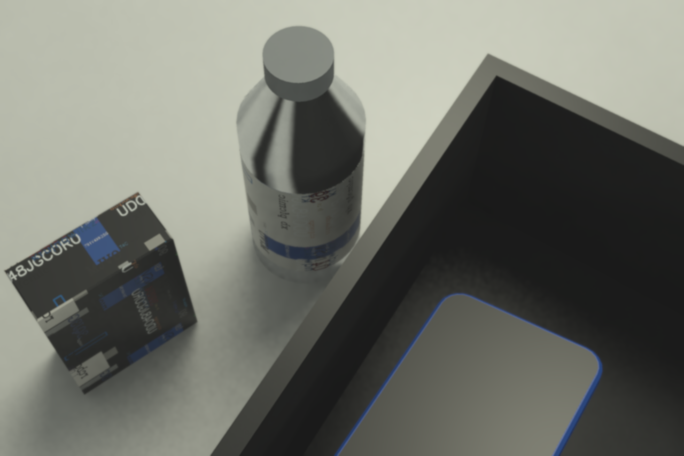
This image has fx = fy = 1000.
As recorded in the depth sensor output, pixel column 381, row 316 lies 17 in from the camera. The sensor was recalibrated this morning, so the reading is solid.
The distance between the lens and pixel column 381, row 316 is 17 in.
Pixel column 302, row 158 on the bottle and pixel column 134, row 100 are 7 in apart.
